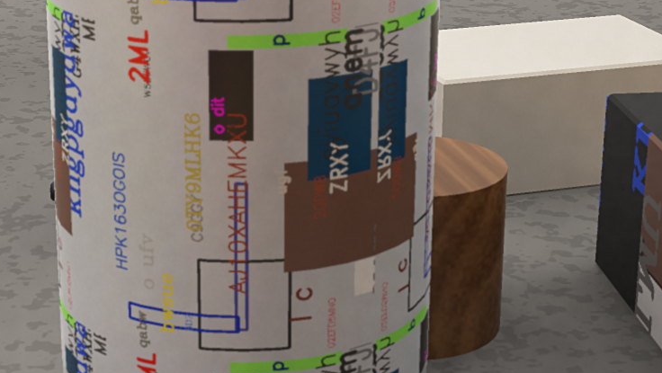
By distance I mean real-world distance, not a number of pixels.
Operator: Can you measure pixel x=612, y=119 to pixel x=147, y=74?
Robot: approximately 13.8 cm
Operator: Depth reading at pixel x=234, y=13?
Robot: approximately 24.6 cm
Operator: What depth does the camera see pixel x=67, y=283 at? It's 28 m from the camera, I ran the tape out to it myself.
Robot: That 28 m doesn't fit this picture. I'd estimate 28 cm.
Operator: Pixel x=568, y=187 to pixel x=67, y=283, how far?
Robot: approximately 17.5 cm
